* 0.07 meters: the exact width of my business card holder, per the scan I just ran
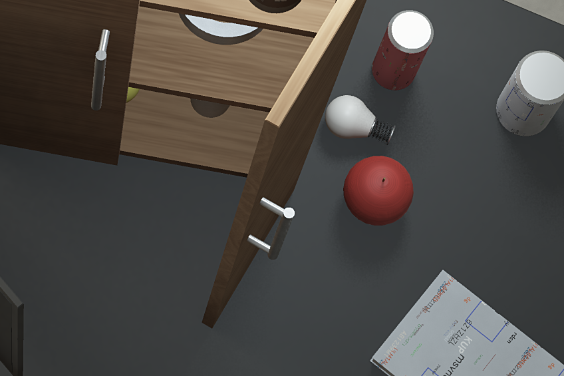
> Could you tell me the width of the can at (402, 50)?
The width across the can at (402, 50) works out to 0.05 meters.
